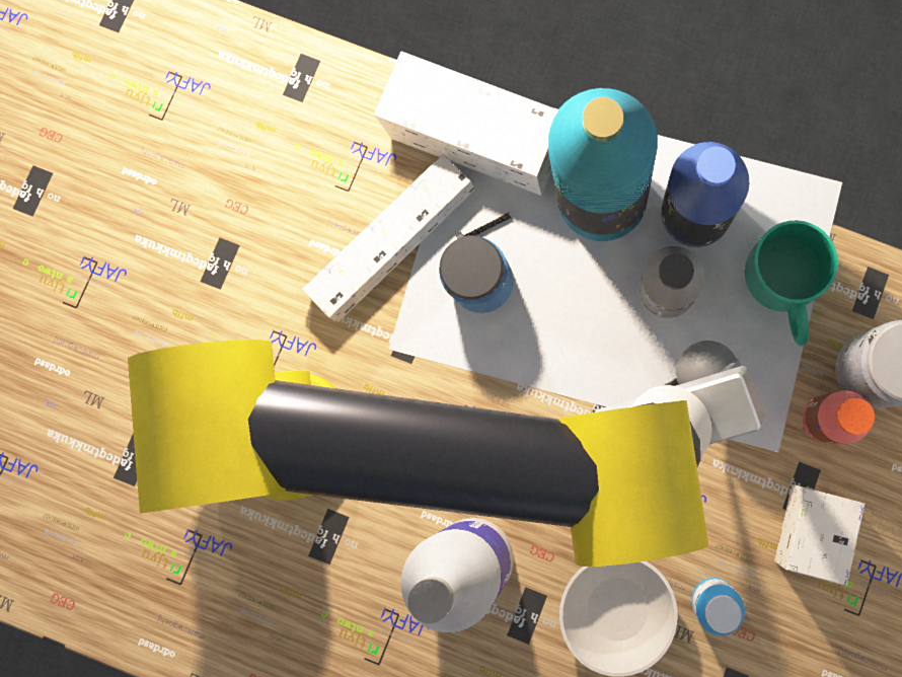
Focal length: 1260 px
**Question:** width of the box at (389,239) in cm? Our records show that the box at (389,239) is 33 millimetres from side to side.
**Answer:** 3.3cm

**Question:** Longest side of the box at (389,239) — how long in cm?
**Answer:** roughly 13.5cm

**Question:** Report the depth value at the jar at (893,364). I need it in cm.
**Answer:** roughly 78.6cm

